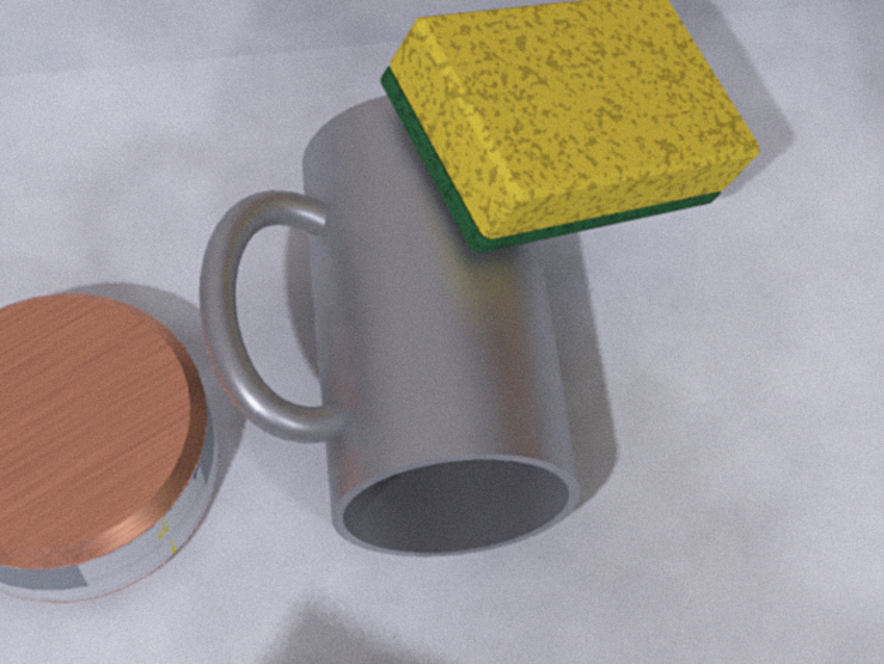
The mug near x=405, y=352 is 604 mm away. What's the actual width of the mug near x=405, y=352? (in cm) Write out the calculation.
Depth ≈ 60.4 cm (given)
Edges: (278, 190), (551, 527)
Apparent size = √((551 - 278)² + (527 - 190)²) = 434 px
Focal length ≈ 1580 px
True size = depth · apparent size / focal length = 60.4 · 434 / 1580 = 16.6 cm
